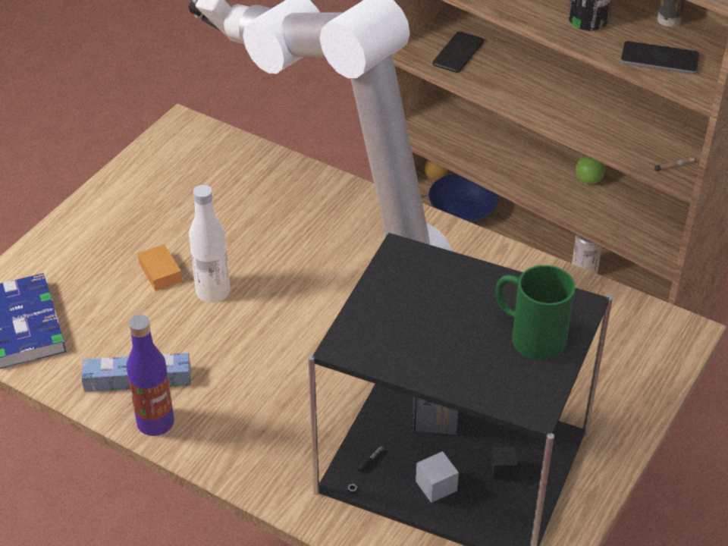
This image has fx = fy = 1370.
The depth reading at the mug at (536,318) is 1.82 m.
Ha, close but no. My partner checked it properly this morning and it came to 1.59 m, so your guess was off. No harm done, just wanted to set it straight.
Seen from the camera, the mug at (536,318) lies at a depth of 1.59 m.
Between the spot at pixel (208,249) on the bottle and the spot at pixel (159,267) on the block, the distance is 0.13 m.
